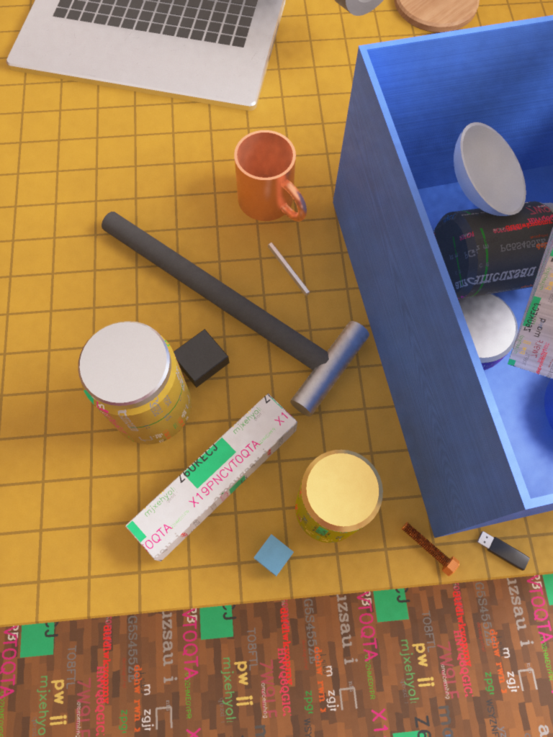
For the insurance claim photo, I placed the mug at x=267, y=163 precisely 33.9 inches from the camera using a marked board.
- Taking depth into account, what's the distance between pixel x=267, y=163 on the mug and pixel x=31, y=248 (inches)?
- Roughly 14.1 inches.
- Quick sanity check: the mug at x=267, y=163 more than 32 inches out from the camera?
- Yep.
